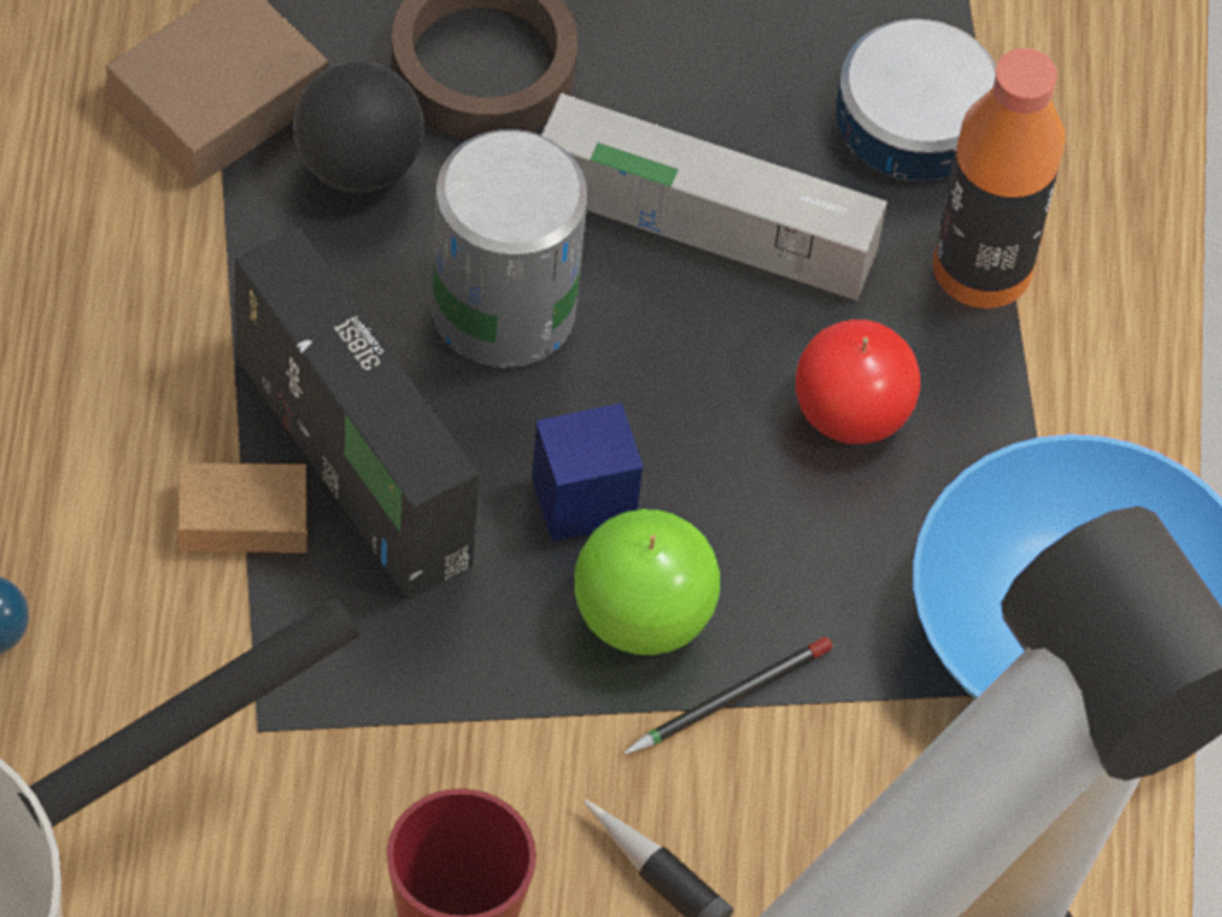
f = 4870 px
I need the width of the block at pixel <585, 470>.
Approximately 0.06 meters
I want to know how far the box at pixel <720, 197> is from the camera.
Approximately 2.48 meters
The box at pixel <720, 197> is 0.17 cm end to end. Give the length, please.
That 0.17 cm doesn't fit this picture. I'd estimate 0.17 meters.
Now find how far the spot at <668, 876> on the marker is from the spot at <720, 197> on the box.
Approximately 0.37 meters
